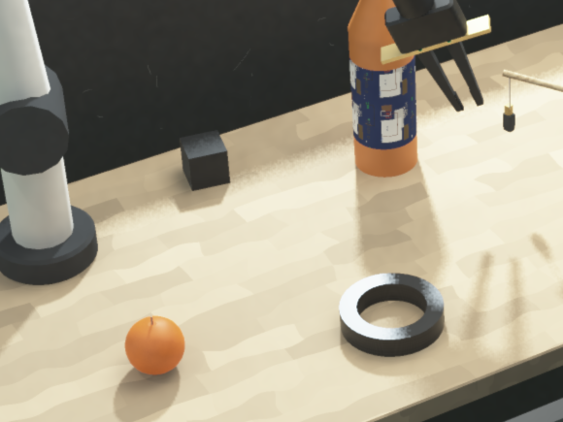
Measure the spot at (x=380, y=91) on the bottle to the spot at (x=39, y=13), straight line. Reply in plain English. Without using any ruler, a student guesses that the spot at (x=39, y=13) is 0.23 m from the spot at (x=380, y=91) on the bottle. Measured point to point, the spot at (x=380, y=91) on the bottle and the spot at (x=39, y=13) are 0.42 m apart.
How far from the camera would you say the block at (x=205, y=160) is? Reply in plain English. The z-distance from the camera to the block at (x=205, y=160) is 2.39 m.
